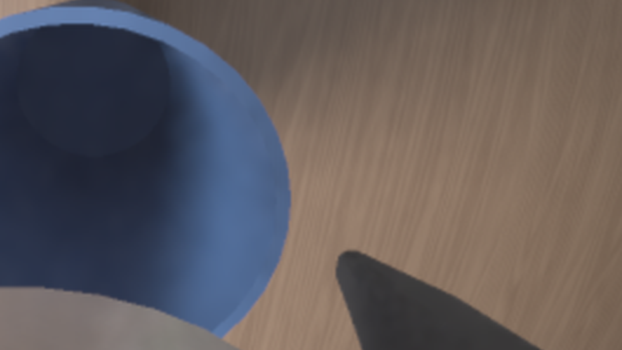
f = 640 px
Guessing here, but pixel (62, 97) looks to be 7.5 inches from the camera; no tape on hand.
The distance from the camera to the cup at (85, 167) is 8.2 inches.
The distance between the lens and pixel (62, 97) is 8 inches.
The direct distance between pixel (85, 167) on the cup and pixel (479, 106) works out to 6.2 inches.
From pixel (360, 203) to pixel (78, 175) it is 4.4 inches.
